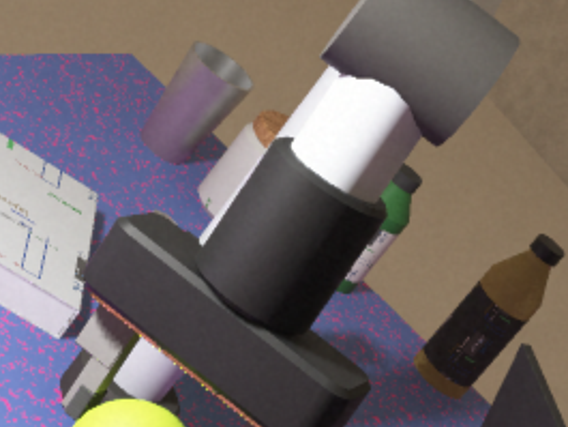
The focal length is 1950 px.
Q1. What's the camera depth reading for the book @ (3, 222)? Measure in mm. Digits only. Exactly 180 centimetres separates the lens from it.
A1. 1800

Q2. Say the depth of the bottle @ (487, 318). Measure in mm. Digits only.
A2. 2189

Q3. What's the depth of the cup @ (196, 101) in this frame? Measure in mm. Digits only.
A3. 2216

